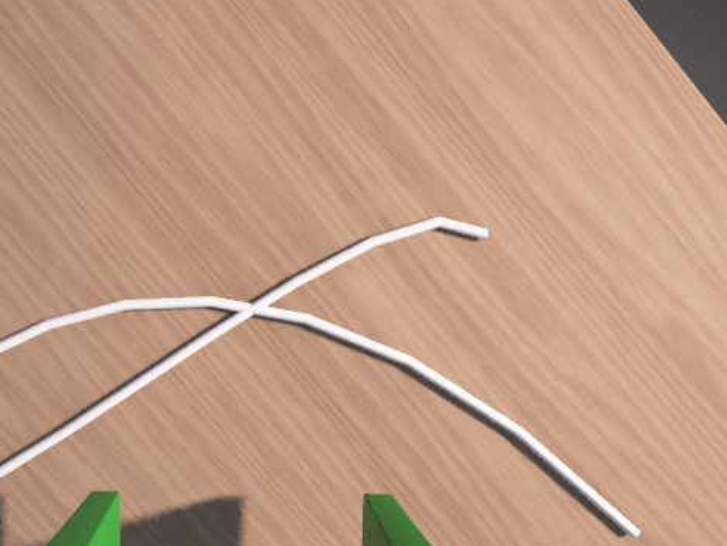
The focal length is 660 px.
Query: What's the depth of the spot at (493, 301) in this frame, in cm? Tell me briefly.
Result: Roughly 19.9 centimeters.
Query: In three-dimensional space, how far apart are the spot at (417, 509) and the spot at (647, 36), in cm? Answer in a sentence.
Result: My estimate is 14.9 centimeters.
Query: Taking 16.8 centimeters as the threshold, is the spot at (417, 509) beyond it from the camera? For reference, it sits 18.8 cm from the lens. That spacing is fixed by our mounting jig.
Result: Yes
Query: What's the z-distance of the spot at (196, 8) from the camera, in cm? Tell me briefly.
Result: 17.4 centimeters from the camera.
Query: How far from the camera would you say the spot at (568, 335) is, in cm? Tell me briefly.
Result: 19.5 centimeters from the camera.
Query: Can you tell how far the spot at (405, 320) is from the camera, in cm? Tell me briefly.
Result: 18.7 centimeters.
